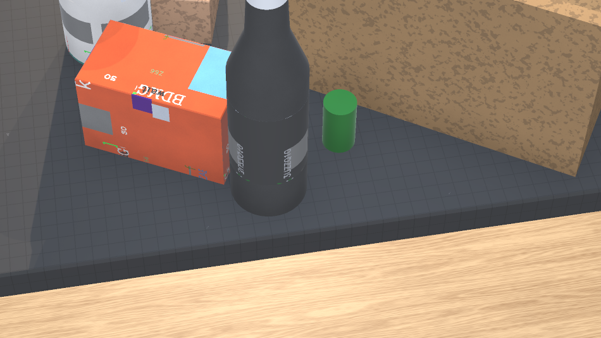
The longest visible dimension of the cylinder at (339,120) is 5.3 centimetres.
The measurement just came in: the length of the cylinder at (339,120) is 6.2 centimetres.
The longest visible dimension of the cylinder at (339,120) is 6.2 centimetres.
